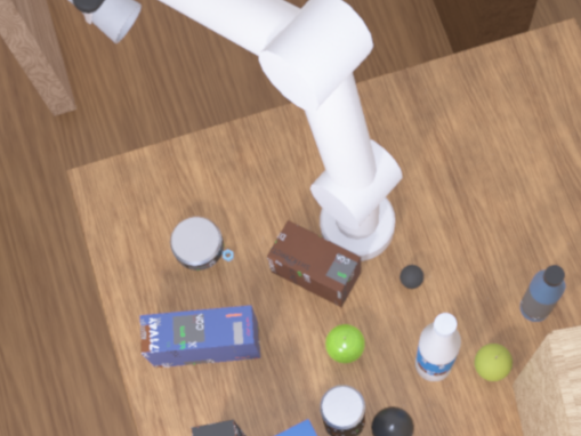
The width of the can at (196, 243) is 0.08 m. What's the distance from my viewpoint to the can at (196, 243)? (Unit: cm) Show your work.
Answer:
Physical size ≈ 8.0 cm, as given
Opposite edges: (173, 254), (219, 231)
Apparent size = √((219 − 173)² + (254 − 231)²) = 51 px
Focal length ≈ 950 px
Depth = focal length × physical size / apparent size = 950 × 8.0 / 51 = 149.0 cm
